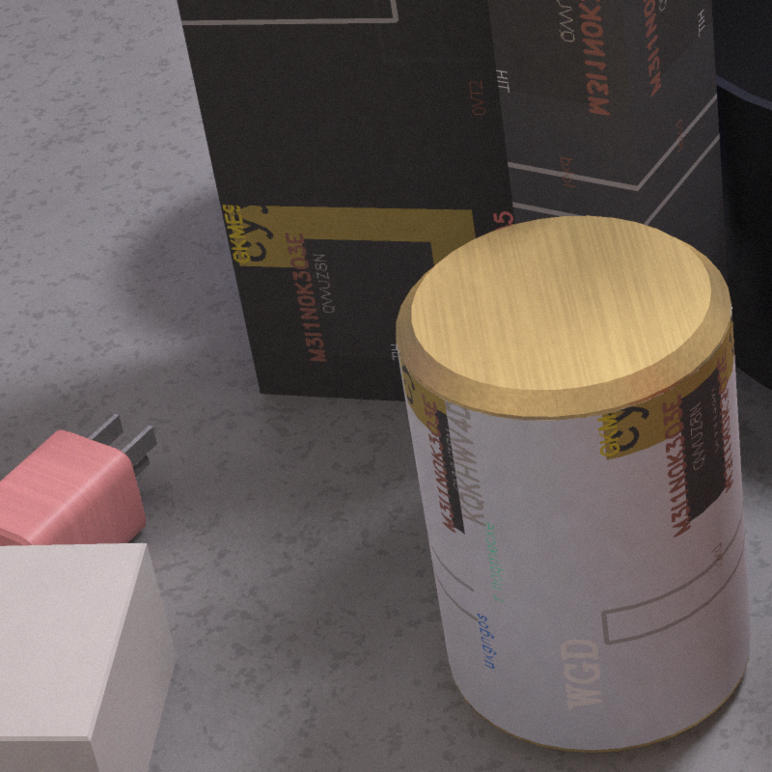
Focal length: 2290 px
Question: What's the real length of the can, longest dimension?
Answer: 12.6 cm

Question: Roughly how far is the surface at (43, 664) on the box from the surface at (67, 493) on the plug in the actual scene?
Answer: 8.1 cm

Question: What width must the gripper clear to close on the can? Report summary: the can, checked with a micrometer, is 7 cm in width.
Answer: 7 cm

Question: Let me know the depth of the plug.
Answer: 60.2 cm

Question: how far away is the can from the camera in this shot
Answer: 47.8 cm

